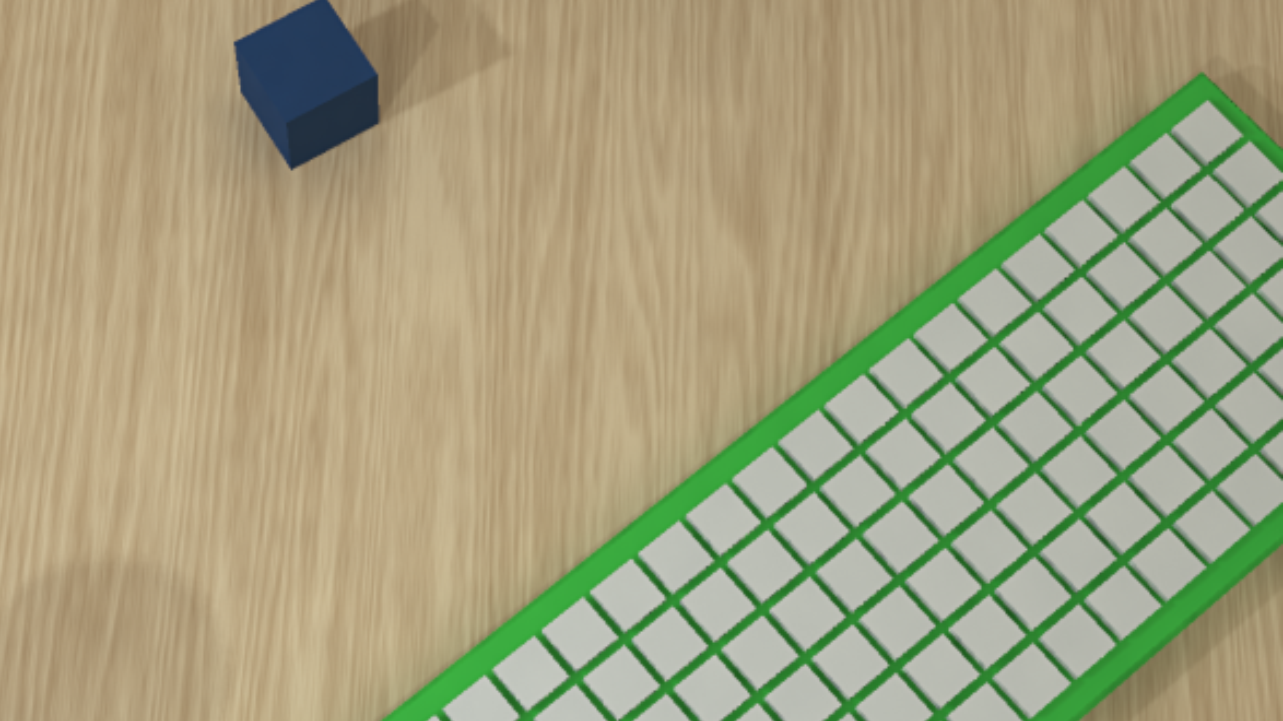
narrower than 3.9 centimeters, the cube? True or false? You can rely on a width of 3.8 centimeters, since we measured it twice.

True.

